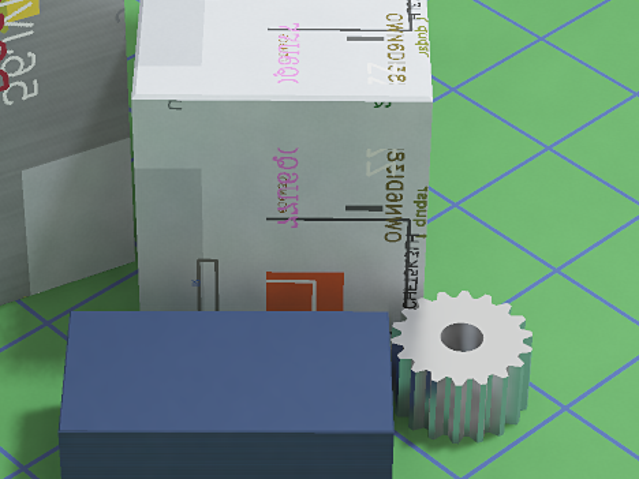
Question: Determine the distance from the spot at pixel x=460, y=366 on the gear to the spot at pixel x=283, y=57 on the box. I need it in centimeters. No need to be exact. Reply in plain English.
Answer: Measured point to point, the spot at pixel x=460, y=366 on the gear and the spot at pixel x=283, y=57 on the box are 7 cm apart.

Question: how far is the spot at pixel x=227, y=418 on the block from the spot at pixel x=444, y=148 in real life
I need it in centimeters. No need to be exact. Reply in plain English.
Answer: The spot at pixel x=227, y=418 on the block and the spot at pixel x=444, y=148 are 13 cm apart.

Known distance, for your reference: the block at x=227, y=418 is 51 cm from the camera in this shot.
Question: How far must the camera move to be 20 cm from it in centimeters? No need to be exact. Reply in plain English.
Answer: It works out to 31 cm.

